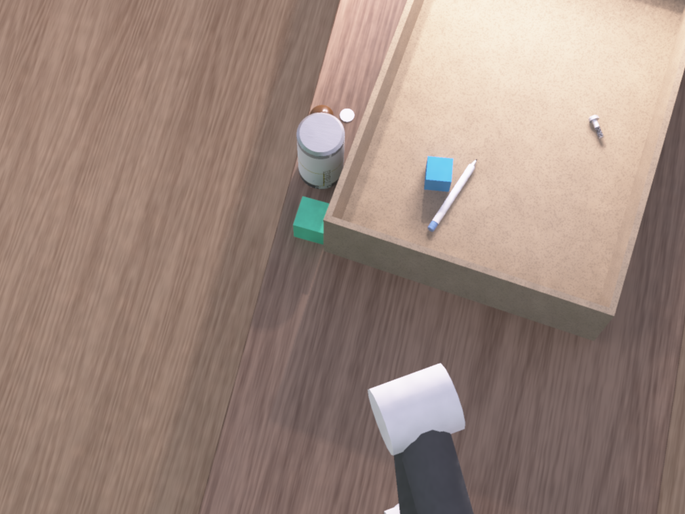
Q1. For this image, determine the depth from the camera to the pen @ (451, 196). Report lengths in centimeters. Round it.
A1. The distance between the lens and the pen @ (451, 196) is 167 centimeters.

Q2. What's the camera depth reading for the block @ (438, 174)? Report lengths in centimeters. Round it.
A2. The block @ (438, 174) sits 165 centimeters from the camera.

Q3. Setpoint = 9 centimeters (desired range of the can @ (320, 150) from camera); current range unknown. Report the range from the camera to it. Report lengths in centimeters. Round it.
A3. The distance between the lens and the can @ (320, 150) is 157 centimeters.

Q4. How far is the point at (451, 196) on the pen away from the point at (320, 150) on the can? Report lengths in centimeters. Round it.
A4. Measured in 3D, the distance from the point at (451, 196) on the pen to the point at (320, 150) on the can is 22 centimeters.

